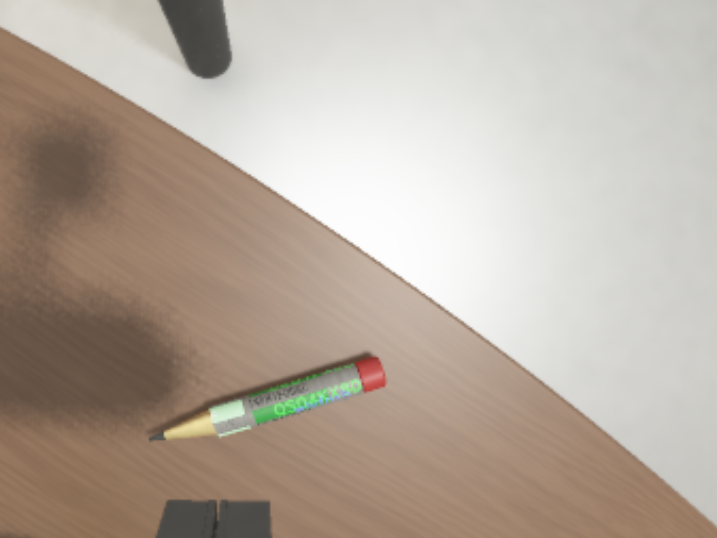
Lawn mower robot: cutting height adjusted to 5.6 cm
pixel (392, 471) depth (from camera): 27.6 cm
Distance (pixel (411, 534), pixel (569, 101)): 104.6 cm
